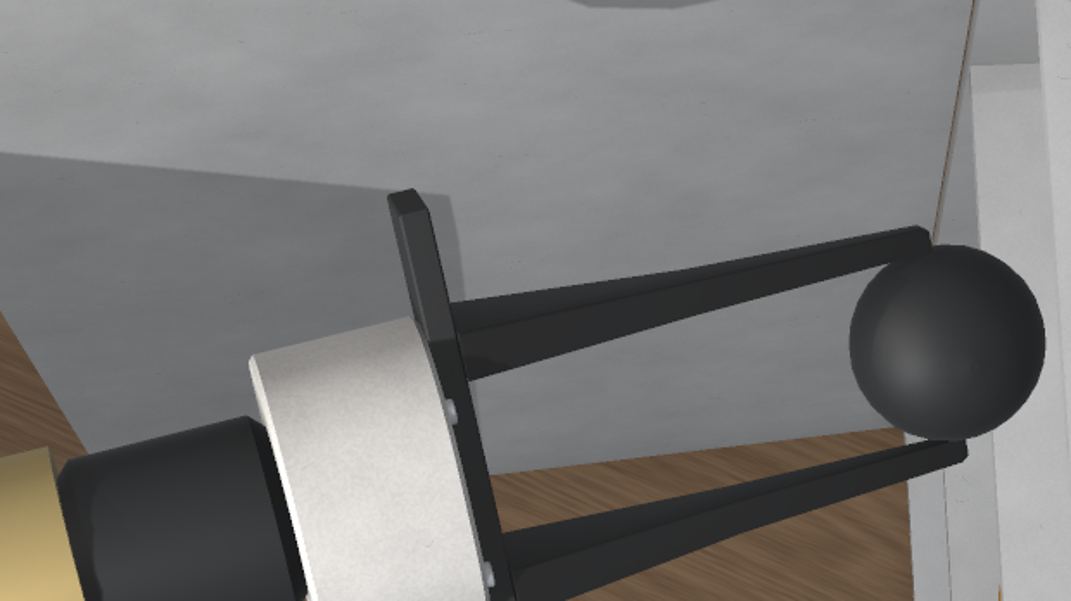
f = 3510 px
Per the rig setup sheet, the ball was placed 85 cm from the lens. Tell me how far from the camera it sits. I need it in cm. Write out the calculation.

Distance from the camera = 85.0 cm (given)
So the depth is 85.0 cm.
